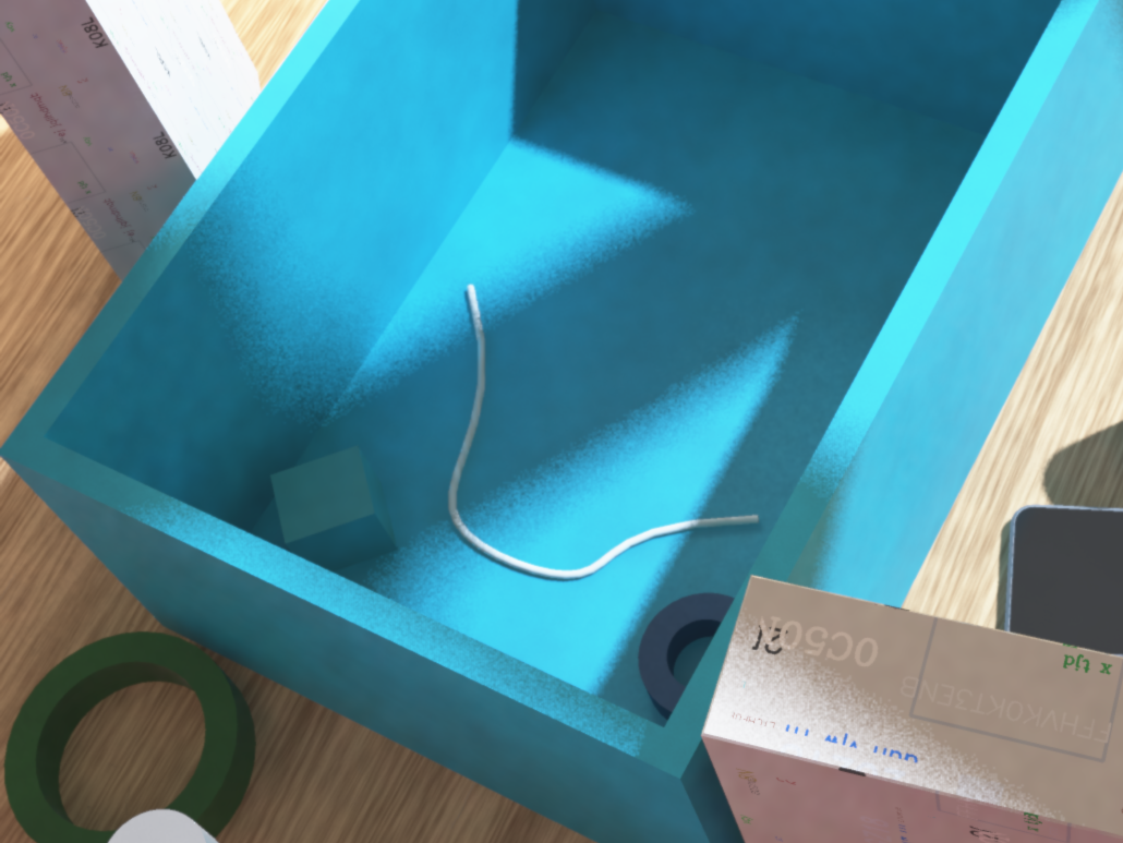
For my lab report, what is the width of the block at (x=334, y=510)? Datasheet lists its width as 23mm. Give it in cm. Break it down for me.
True size ≈ 2.3 cm (your figure)
No estimate is needed, so the answer is 2.3 cm.
